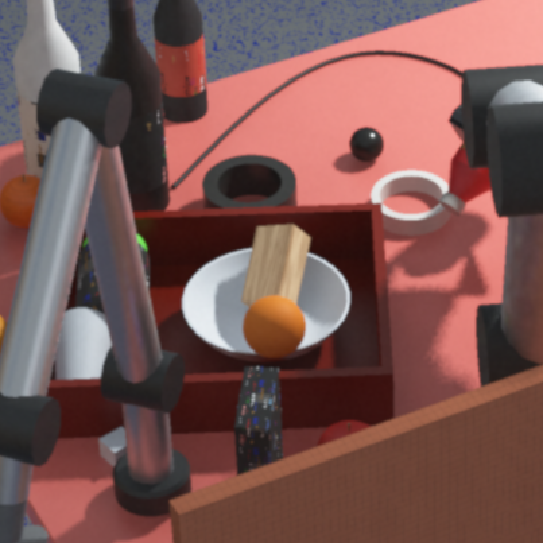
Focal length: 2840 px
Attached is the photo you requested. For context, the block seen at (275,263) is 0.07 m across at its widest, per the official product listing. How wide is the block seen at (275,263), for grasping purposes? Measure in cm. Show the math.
True size = 7.0 cm, as given
No estimate is needed, so the answer is 7.0 cm.
